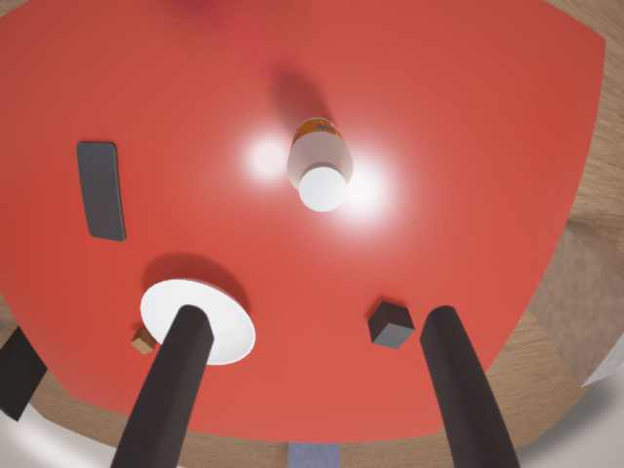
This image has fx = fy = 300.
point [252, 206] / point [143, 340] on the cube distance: 33 cm
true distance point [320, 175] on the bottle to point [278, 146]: 17 cm
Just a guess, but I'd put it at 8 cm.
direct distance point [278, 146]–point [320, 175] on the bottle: 17 cm
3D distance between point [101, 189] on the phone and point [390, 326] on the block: 45 cm
